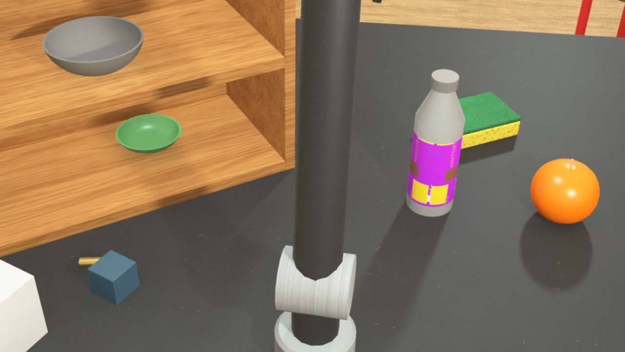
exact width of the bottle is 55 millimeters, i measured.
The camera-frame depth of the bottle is 935 millimeters.
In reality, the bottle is 55 millimeters wide.
